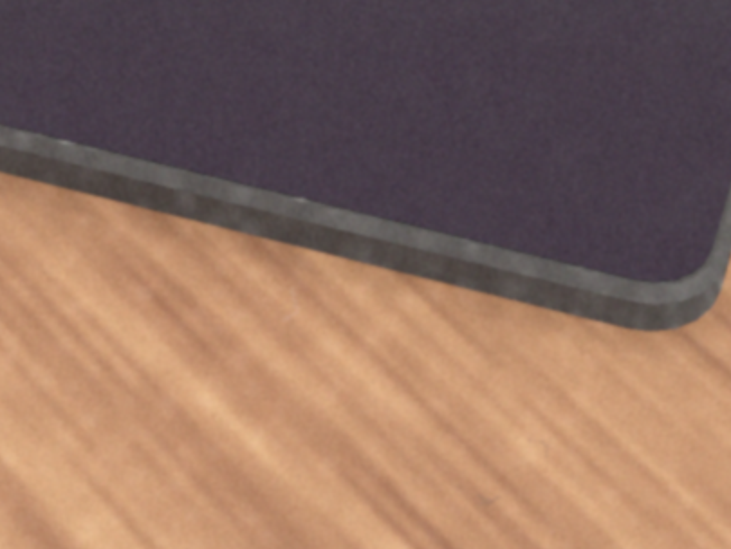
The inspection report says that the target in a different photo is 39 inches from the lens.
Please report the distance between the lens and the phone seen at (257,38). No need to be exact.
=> It's roughly 13 inches from the lens.
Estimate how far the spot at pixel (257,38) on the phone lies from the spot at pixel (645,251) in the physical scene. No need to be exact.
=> approx 2 inches
